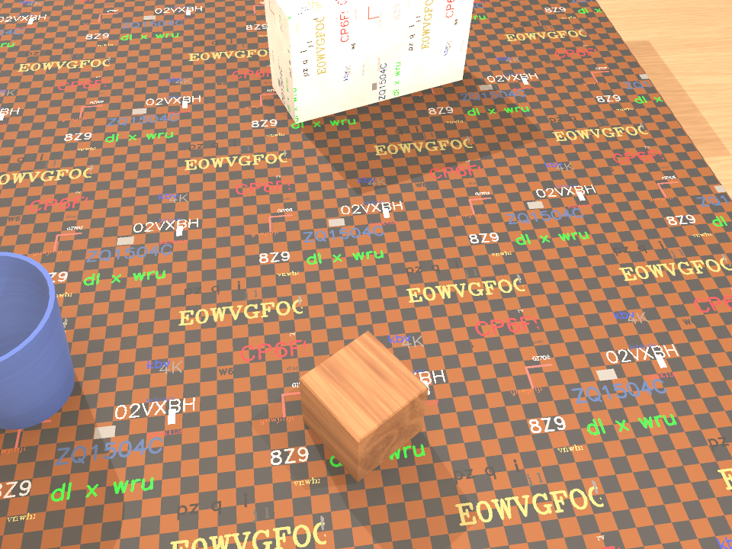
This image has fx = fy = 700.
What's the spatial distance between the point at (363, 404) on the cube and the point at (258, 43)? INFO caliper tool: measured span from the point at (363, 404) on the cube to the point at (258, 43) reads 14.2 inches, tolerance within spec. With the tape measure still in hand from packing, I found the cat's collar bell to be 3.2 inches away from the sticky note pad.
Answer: 14.2 inches
